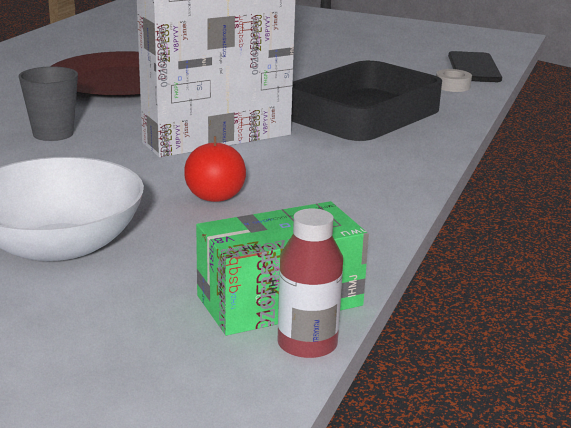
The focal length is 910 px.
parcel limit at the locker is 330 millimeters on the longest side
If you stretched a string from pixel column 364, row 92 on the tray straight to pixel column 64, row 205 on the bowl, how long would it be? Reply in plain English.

roughly 543 millimeters

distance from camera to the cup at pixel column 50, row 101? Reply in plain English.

Somewhere near 1085 millimeters.

